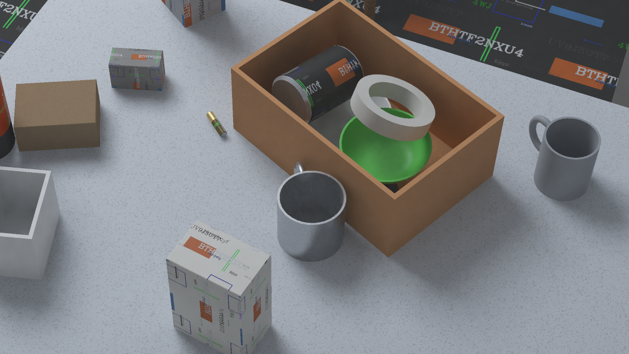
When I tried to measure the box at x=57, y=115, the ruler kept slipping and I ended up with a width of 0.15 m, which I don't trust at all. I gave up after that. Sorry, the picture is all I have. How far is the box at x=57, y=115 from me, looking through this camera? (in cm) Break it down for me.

Actual size ≈ 11.5 cm
Edge pixels: (14, 117), (99, 113)
Apparent size = √((99 − 14)² + (117 − 113)²) = 85 px
Focal length ≈ 1310 px
Distance from the camera = focal length × actual size ÷ apparent size = 1310 × 11.5 ÷ 85 = 177.2 cm
